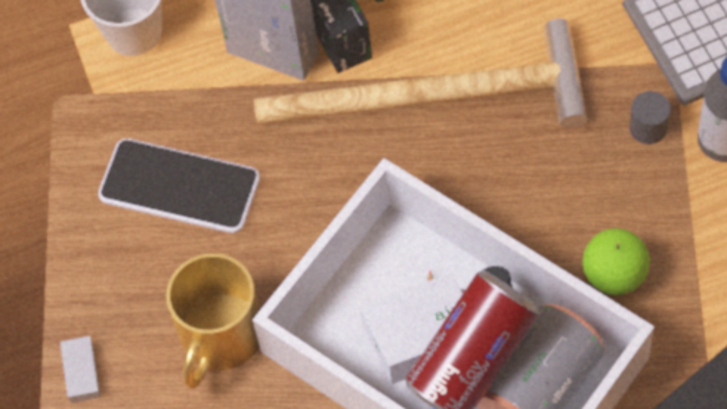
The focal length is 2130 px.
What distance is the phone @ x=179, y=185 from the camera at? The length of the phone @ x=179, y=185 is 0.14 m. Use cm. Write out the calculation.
True size = 14.0 cm (as stated)
Opposite edges: (109, 168), (250, 202)
Apparent size = sqrt((250 - 109)^2 + (202 - 168)^2) = 145 px
Distance = focal length * true size / apparent size = 2130 * 14.0 / 145 = 205.7 cm
